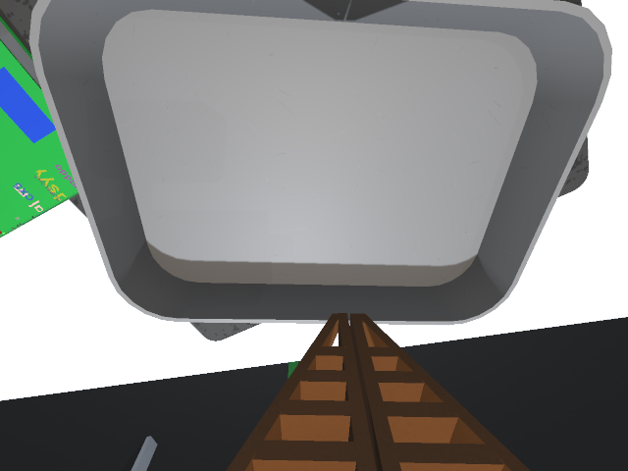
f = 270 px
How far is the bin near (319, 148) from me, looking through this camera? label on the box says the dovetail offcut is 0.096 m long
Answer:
0.21 m.
